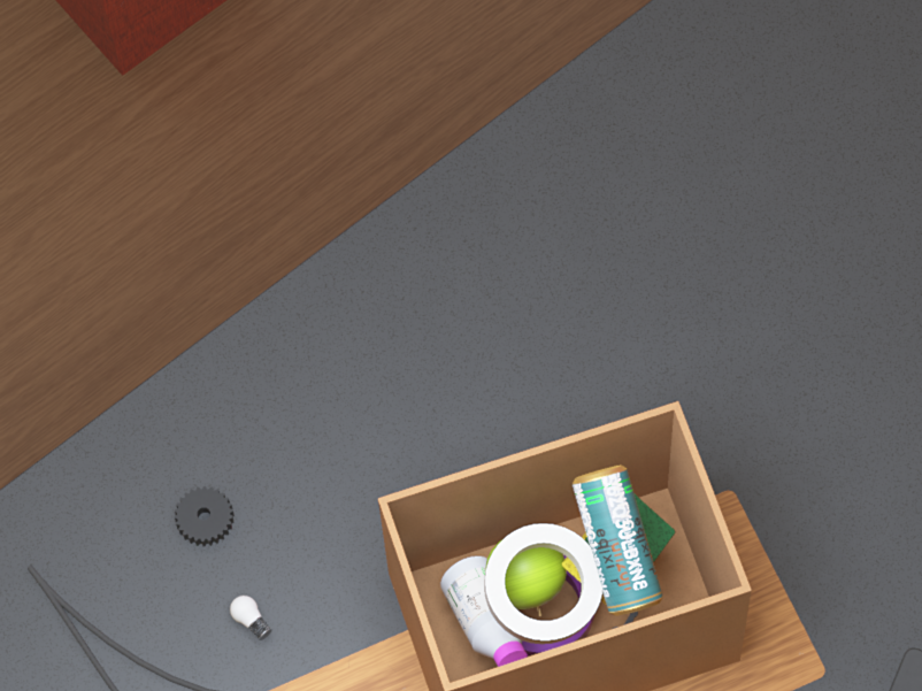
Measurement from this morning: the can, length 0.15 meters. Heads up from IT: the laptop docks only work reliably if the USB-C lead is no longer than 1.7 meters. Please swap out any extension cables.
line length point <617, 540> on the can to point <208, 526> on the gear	0.51 meters.
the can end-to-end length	0.15 meters.
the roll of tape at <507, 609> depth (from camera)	3.59 meters.
